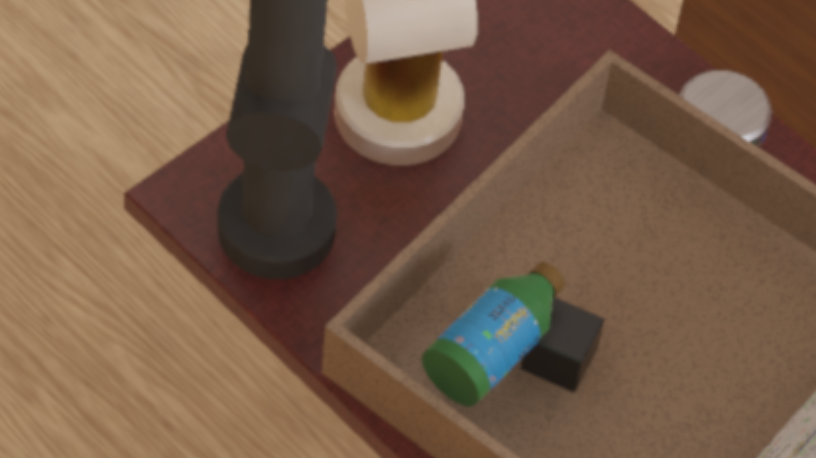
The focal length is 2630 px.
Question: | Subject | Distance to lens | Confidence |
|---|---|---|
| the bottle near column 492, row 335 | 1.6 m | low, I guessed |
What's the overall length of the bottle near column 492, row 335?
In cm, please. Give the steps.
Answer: Distance from the camera ≈ 221.3 cm
Edge pixels: (438, 389), (558, 269)
Apparent span = √((558 − 438)² + (389 − 269)²) = 170 px
Physical span = distance from the camera × apparent span ÷ focal length = 221.3 × 170 ÷ 2630 = 14.3 cm
